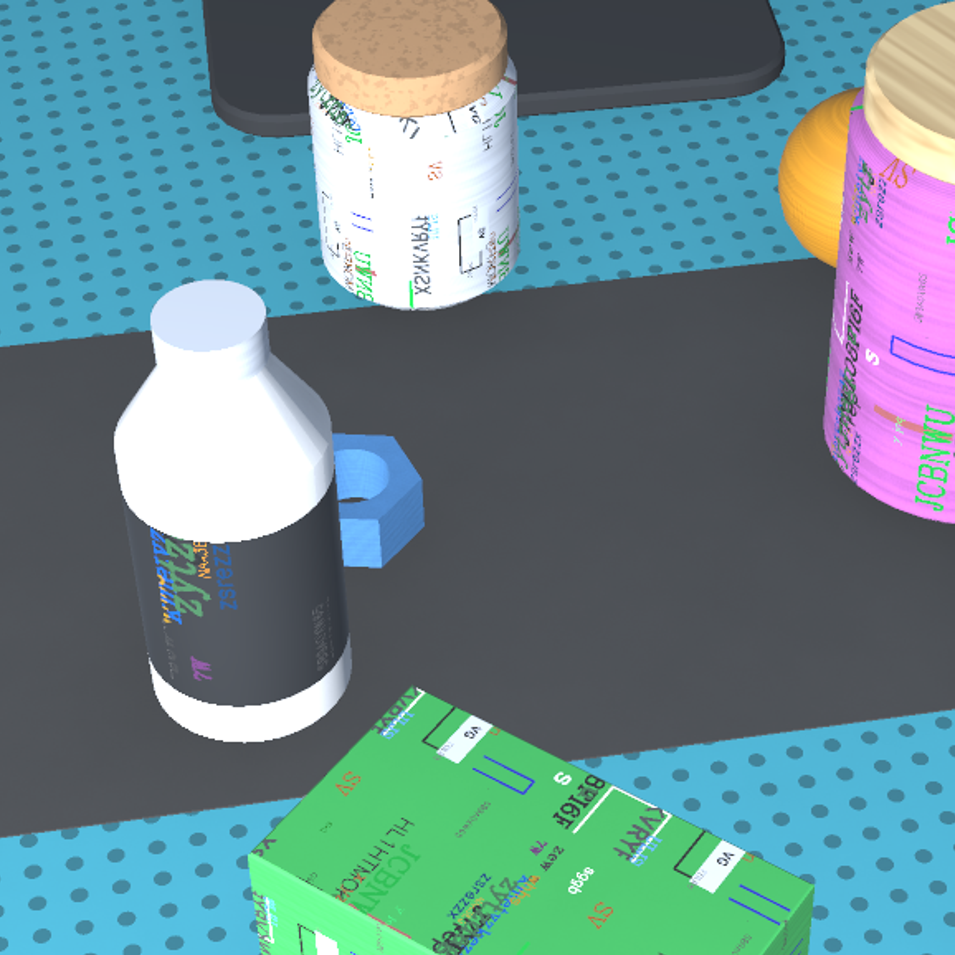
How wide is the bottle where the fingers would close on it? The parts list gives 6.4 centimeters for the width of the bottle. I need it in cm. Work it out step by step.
Physical size = 6.4 cm, as given
So the width is 6.4 cm.
